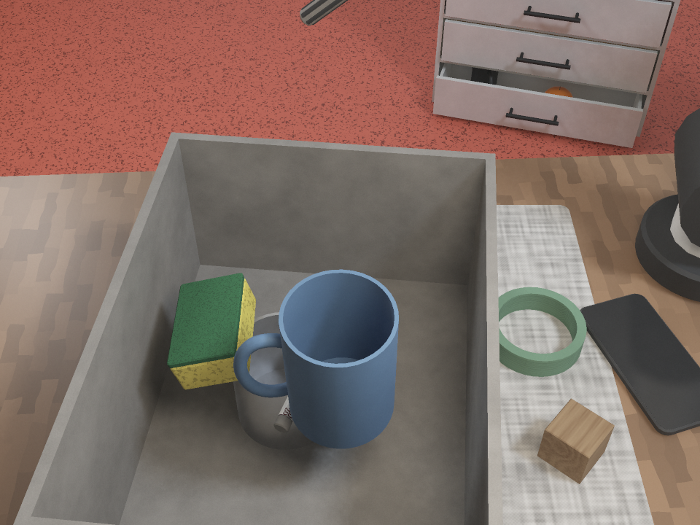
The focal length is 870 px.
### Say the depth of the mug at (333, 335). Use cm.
Approximately 68.7cm

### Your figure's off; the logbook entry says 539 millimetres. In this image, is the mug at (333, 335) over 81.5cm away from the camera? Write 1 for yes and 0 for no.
0

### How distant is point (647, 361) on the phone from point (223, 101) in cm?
Approximately 138.8cm

